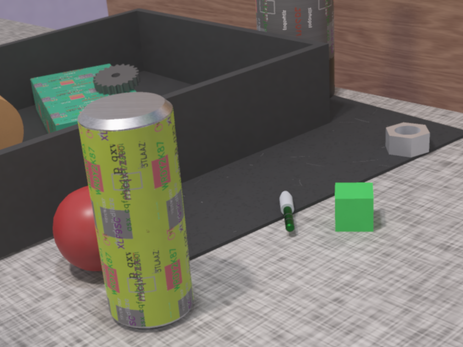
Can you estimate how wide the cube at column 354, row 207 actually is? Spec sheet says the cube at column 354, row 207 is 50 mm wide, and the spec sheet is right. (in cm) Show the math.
Real span = 5.0 cm (given)
No estimate is needed, so the answer is 5.0 cm.
